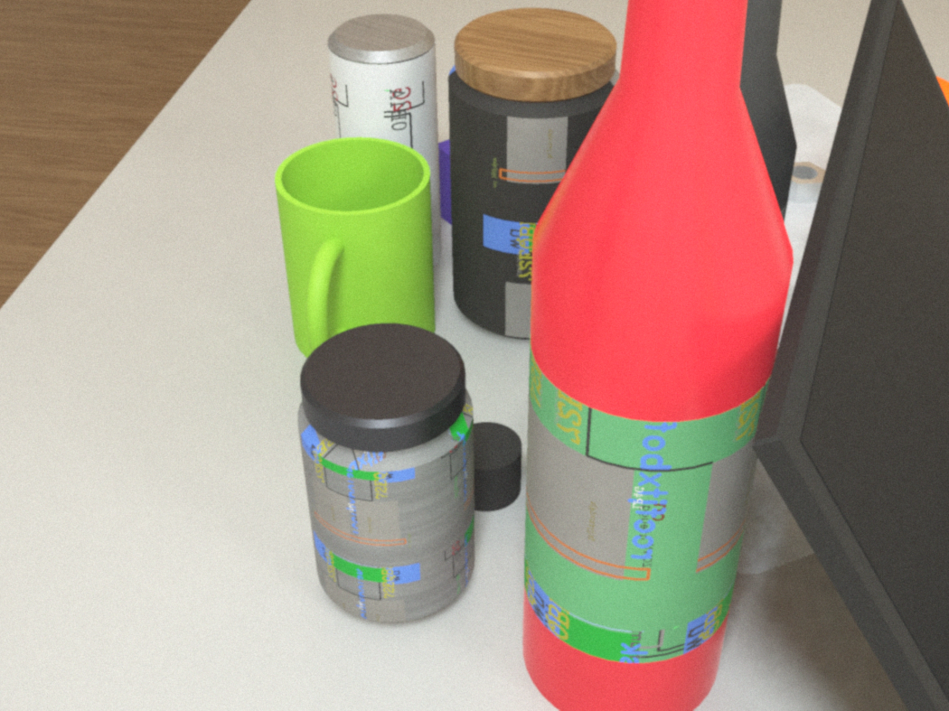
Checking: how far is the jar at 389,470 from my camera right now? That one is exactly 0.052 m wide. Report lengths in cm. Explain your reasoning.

Physical size = 5.2 cm (given)
Edges: (304, 473), (472, 471)
Size in pixels = √((472 - 304)² + (473 - 471)²) = 168 px
Focal length ≈ 1220 px
Depth = focal length · physical size / size in pixels = 1220 · 5.2 / 168 = 37.8 cm
